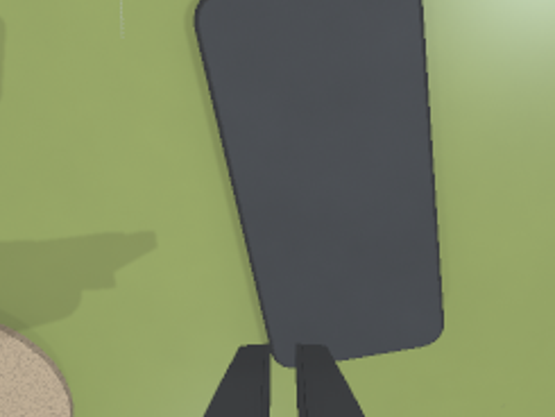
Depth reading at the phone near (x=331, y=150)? around 180 millimetres
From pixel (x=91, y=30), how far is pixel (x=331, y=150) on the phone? around 91 millimetres
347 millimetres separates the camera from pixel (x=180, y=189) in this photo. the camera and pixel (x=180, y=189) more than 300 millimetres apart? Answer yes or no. yes
